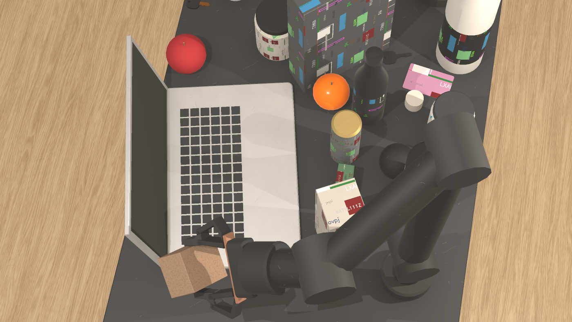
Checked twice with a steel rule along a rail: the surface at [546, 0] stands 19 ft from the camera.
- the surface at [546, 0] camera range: 19 ft.
